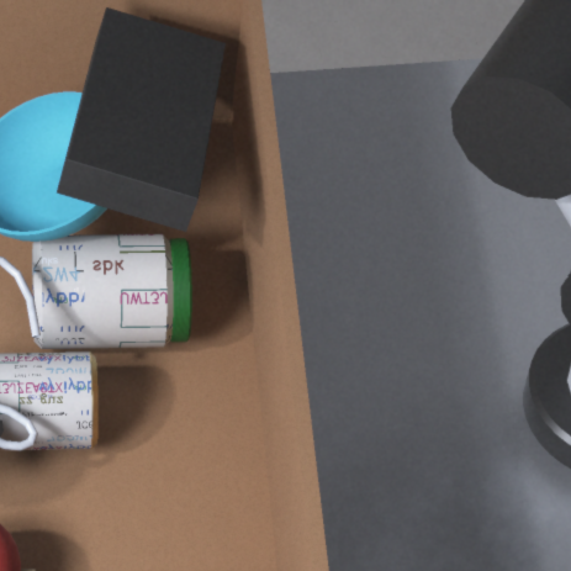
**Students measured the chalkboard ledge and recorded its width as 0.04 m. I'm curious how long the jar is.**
0.12 m.

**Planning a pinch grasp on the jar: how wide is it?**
0.09 m.

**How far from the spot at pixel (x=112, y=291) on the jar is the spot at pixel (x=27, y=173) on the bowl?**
0.14 m.

